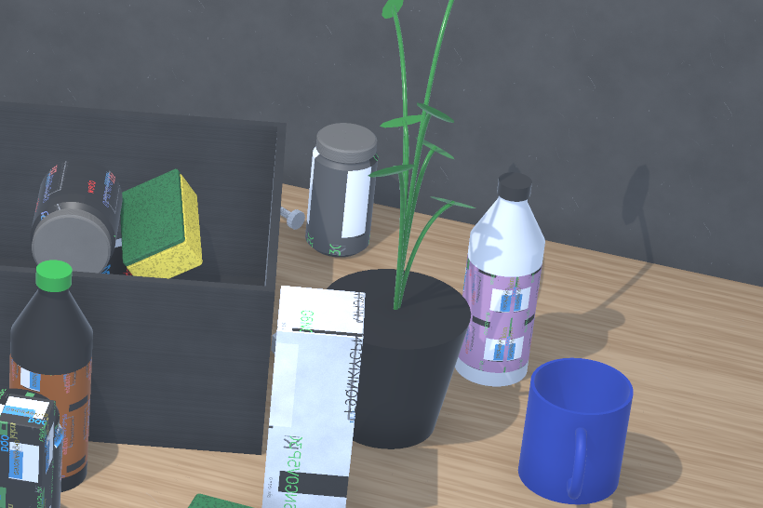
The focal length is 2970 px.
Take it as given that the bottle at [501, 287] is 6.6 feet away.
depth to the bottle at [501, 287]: 6.6 feet
